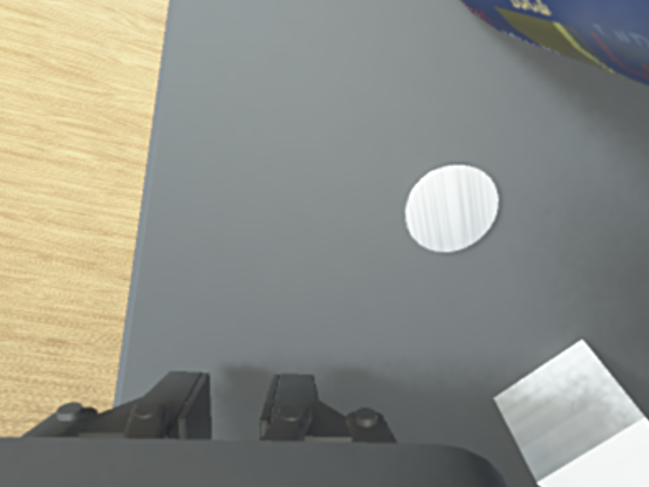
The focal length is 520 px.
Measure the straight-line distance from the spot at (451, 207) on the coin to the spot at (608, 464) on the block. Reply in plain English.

The segment joining the spot at (451, 207) on the coin and the spot at (608, 464) on the block has a length of 8.3 cm.

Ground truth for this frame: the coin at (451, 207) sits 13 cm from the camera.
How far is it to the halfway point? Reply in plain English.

Going by the figure you gave, it's 6.5 cm.

